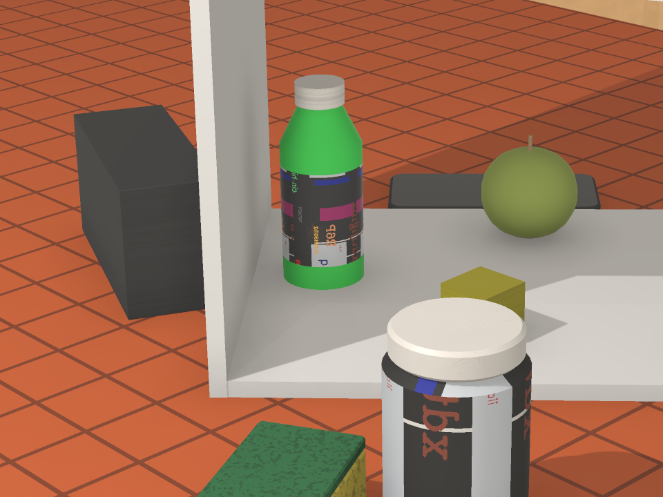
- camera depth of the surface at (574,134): 54.4 inches
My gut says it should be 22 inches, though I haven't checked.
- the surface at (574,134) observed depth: 54.4 inches
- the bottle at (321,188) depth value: 41.7 inches
